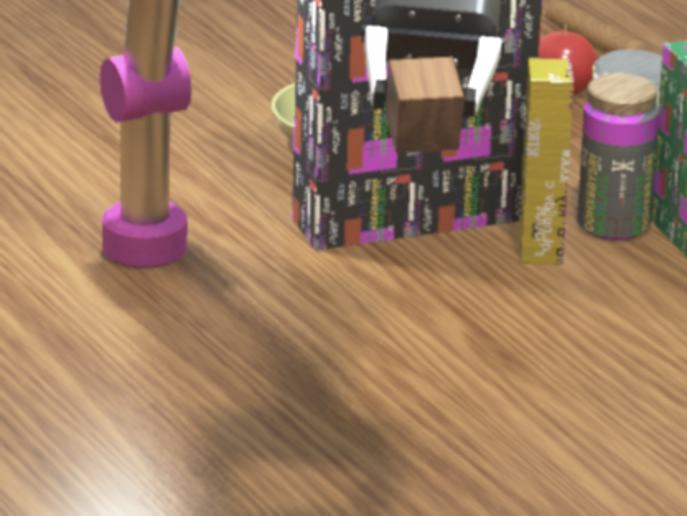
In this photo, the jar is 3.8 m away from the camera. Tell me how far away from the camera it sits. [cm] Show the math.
Depth ≈ 380.0 cm (your figure)
So the depth is 380.0 cm.
